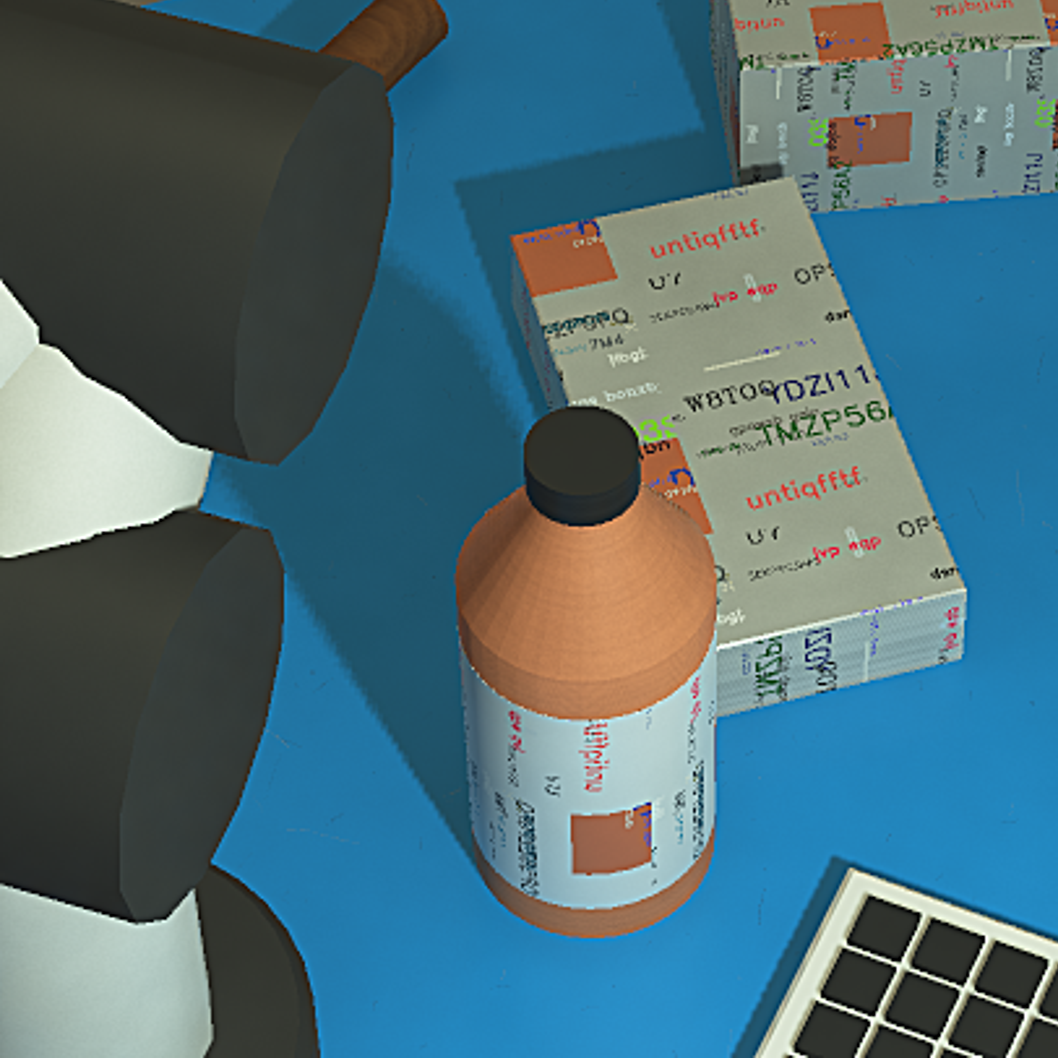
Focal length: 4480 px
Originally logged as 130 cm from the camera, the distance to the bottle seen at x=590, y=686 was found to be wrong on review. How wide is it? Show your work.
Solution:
Depth ≈ 119.5 cm
Opposite edges: (462, 671), (715, 671)
Apparent size = 715 - 462 = 253 px
Actual size = depth · apparent size / focal length = 119.5 · 253 / 4480 = 6.7 cm
